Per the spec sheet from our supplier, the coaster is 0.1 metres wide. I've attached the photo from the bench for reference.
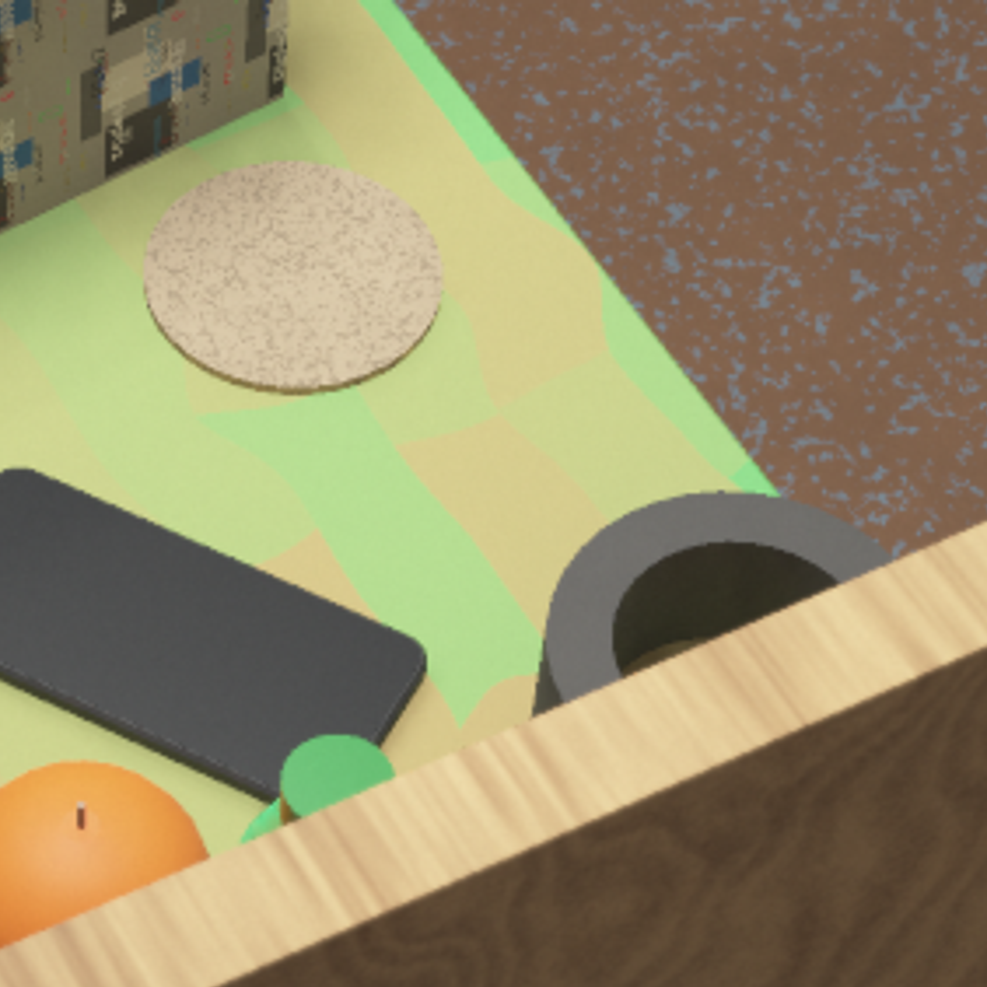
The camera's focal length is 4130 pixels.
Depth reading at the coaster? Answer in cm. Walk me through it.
Actual size = 10.0 cm (from the question)
Edge pixels: (145, 278), (442, 278)
Size in pixels = 442 - 145 = 297 px
Depth = focal length · actual size / size in pixels = 4130 · 10.0 / 297 = 139.1 cm
